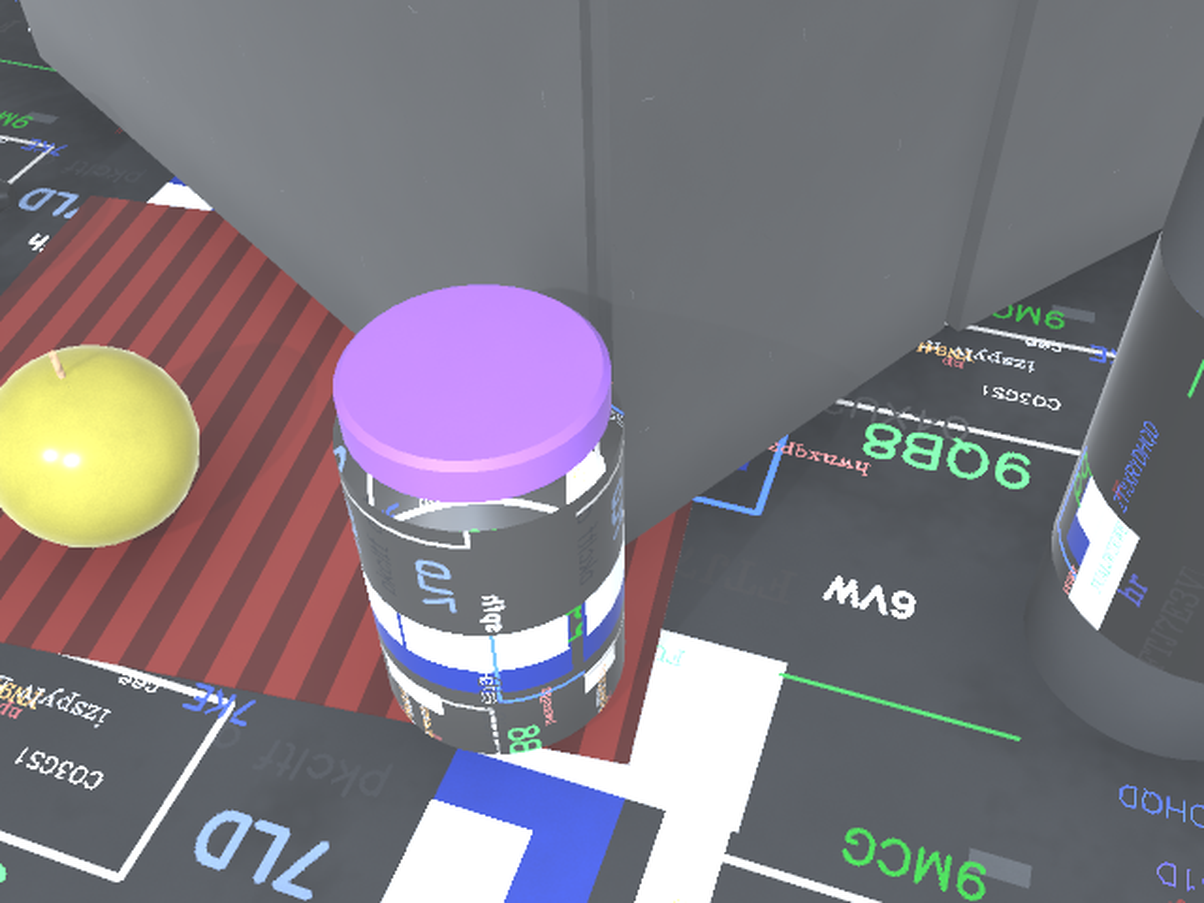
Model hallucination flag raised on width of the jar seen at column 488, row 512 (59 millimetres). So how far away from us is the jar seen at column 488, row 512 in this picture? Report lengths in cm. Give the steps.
Physical size ~ 7.4 cm
Opposite edges: (350, 519), (623, 519)
Size in pixels = 623 - 350 = 273 px
Focal length ~ 1250 px
Depth = focal length * physical size / size in pixels = 1250 * 7.4 / 273 = 33.9 cm
